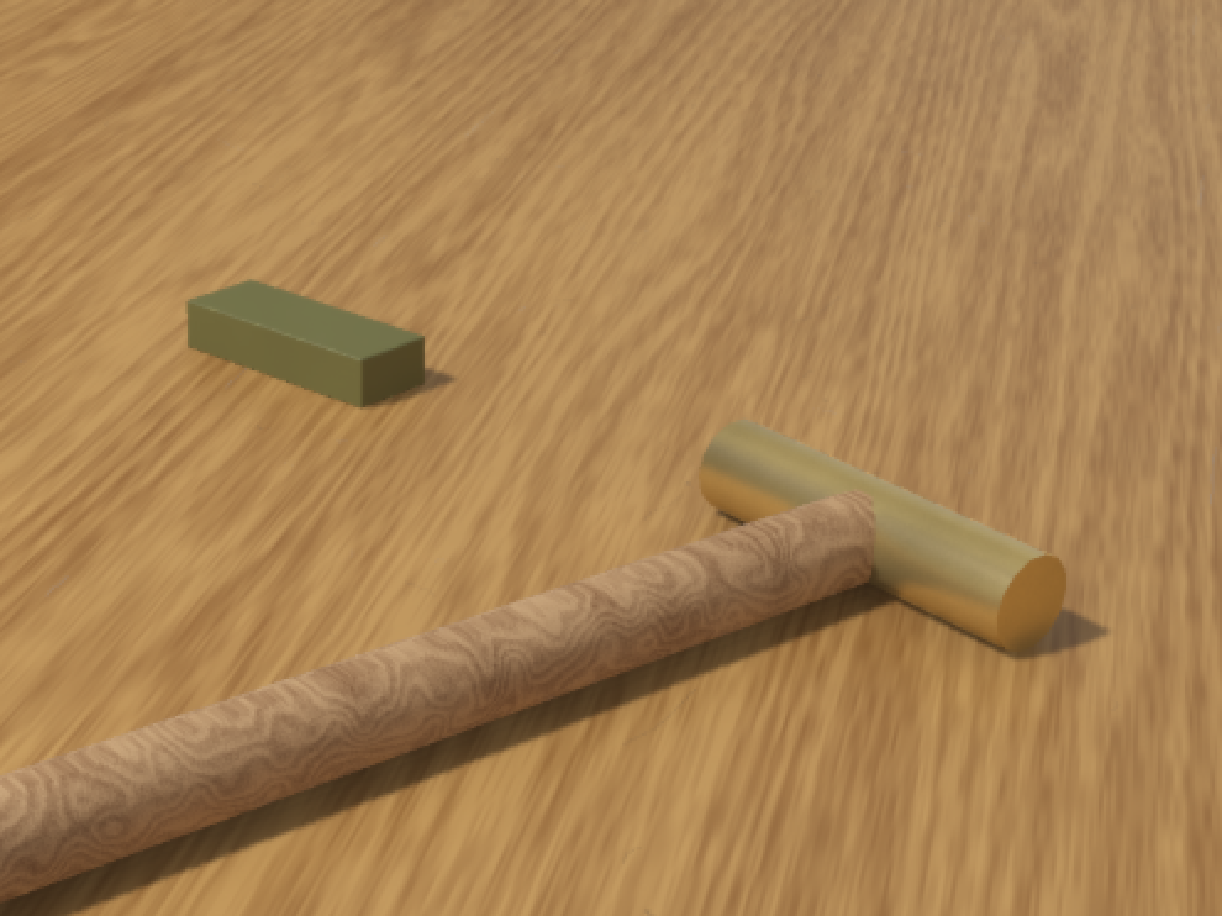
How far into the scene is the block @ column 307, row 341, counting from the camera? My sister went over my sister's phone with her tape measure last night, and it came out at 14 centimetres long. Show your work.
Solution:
True size ≈ 8.4 cm
Edge pixels: (187, 303), (424, 382)
Apparent size = √((424 - 187)² + (382 - 303)²) = 250 px
Focal length ≈ 2460 px
Distance = focal length × true size / apparent size = 2460 × 8.4 / 250 = 82.7 cm
